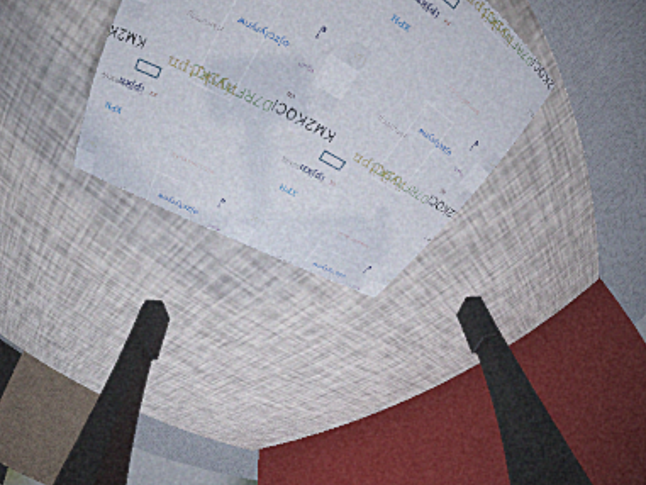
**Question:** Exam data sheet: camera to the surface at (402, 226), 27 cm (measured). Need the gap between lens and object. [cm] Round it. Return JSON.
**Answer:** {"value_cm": 27}

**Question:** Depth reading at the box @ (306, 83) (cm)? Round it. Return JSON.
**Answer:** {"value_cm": 19}

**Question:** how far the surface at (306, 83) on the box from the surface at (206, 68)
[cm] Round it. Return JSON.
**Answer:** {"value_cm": 7}

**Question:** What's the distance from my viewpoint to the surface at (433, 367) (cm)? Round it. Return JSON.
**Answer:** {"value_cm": 57}

